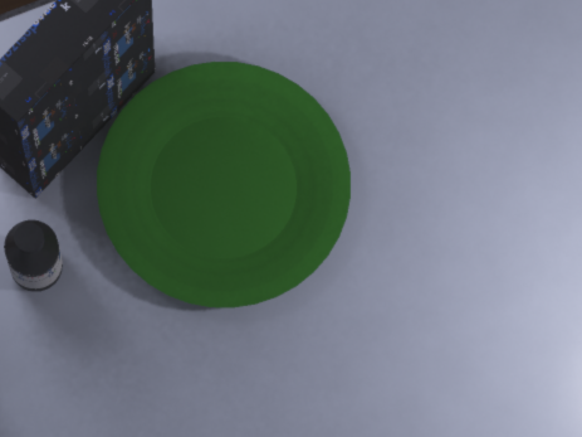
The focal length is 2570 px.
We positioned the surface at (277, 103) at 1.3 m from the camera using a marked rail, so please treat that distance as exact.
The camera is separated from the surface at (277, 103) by 1.3 m.
